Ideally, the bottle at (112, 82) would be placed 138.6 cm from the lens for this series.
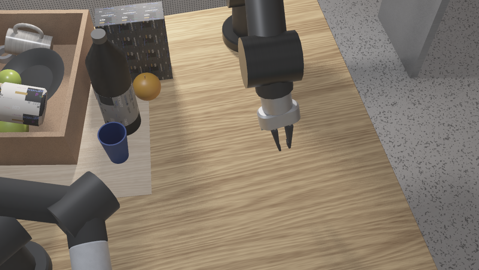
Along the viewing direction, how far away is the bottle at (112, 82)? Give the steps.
Actual span ≈ 8.5 cm
Opposite edges: (93, 86), (130, 77)
Span in pixels = √((130 − 93)² + (86 − 77)²) = 38 px
Focal length ≈ 550 px
Distance from the camera = focal length × actual span ÷ span in pixels = 550 × 8.5 ÷ 38 = 123.0 cm
